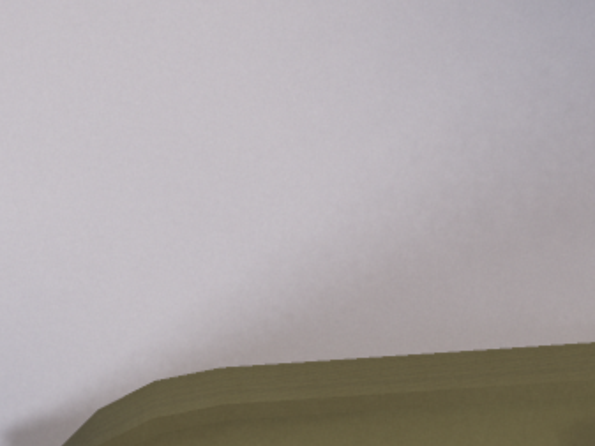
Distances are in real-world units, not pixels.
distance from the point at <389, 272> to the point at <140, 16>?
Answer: about 5.8 cm
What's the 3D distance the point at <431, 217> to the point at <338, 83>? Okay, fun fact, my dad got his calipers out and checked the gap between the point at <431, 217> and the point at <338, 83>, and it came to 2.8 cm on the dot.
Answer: 2.8 cm
